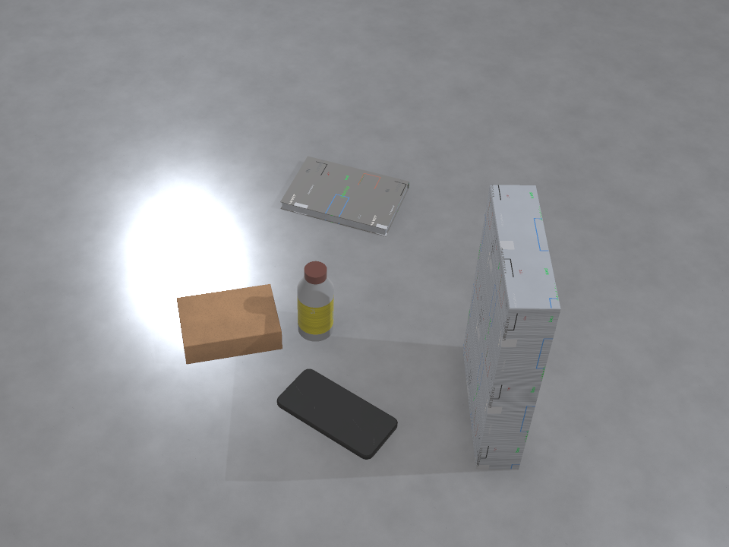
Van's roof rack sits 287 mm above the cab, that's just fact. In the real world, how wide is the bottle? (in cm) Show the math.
Distance ~ 134.7 cm
Edge pixels: (298, 301), (333, 301)
Apparent size = 333 - 298 = 35 px
Focal length ~ 1010 px
Real size = distance * apparent size / focal length = 134.7 * 35 / 1010 = 4.7 cm
